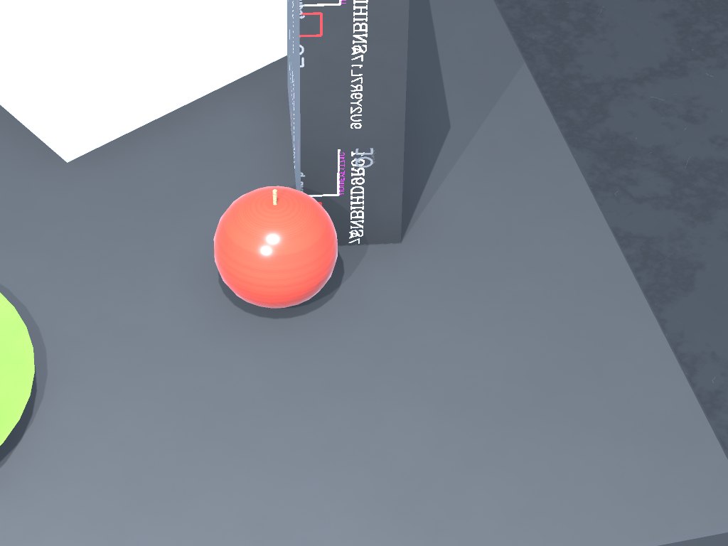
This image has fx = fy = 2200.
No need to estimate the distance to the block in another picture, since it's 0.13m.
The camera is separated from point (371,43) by 1.3m.
